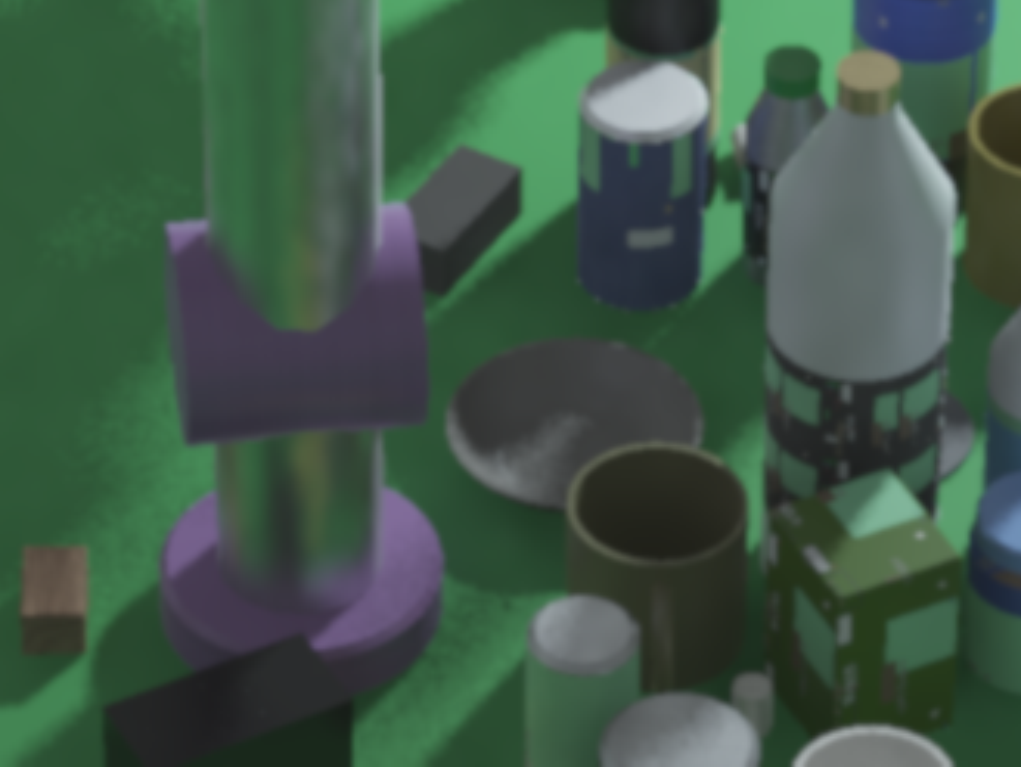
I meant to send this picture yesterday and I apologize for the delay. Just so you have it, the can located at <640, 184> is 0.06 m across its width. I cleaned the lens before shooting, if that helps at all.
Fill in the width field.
That's given as 0.06 m.
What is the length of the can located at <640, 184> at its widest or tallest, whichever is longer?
0.13 m.
